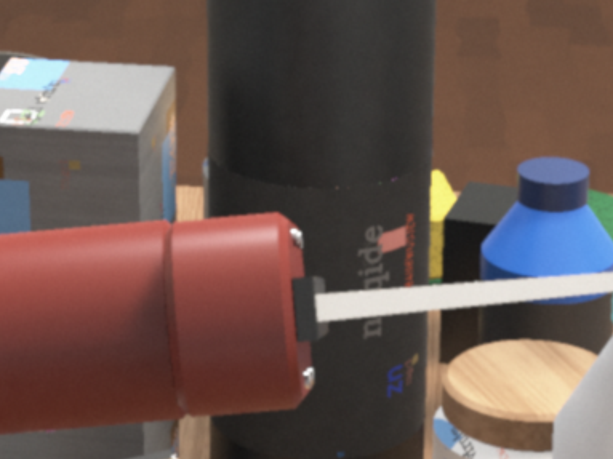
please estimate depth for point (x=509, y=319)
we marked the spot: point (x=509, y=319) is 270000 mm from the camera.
Roughly 1134 mm. The 270000 mm figure must have the wrong number or unit.
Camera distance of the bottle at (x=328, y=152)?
1012 mm
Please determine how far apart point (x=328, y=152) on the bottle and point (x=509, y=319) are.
159 mm
